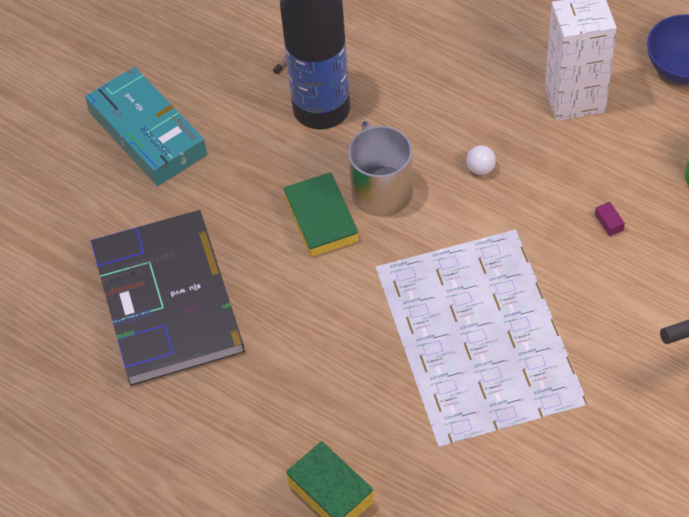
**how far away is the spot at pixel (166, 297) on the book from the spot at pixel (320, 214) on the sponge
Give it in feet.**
0.8 feet.

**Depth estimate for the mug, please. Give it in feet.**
7.9 feet.

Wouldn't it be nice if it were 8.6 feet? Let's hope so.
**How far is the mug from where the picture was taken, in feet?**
7.9 feet.

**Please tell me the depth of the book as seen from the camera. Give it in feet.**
7.4 feet.

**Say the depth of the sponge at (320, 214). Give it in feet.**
7.7 feet.

